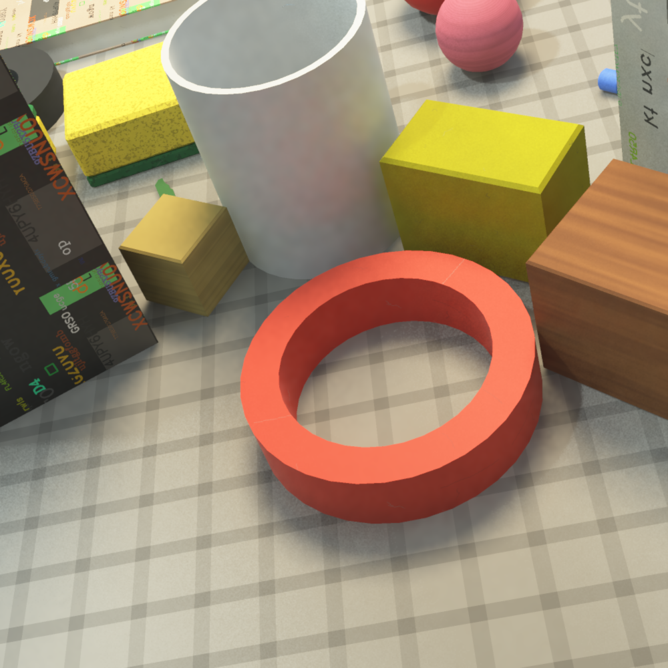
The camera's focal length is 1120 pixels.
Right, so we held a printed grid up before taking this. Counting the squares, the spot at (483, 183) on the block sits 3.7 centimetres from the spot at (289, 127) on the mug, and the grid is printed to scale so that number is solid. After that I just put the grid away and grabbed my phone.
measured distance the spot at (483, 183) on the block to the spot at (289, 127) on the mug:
3.7 centimetres
